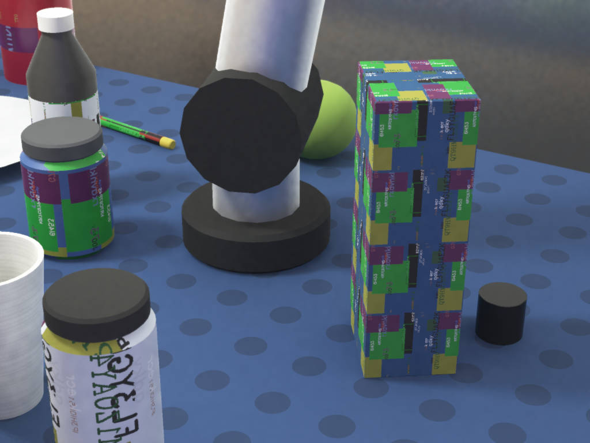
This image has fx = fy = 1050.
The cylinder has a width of 3.3 cm.
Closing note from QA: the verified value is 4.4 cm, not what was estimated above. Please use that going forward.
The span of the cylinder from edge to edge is 4.4 cm.
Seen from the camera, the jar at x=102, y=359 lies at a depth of 73.5 cm.
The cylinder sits 98.4 cm from the camera.
